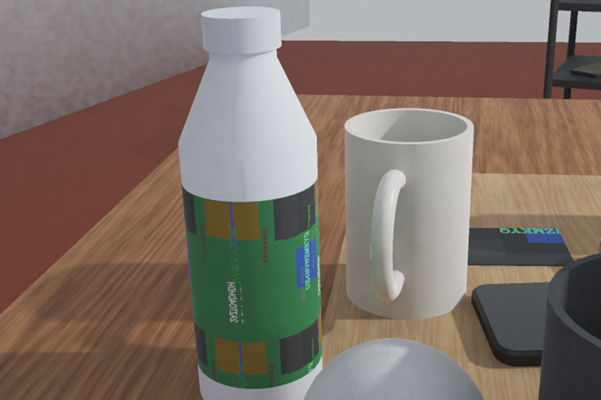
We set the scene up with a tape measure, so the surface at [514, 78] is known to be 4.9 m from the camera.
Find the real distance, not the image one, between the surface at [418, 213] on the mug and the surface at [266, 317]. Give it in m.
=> 0.14
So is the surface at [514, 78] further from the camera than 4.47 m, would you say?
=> yes
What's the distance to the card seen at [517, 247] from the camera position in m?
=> 0.64
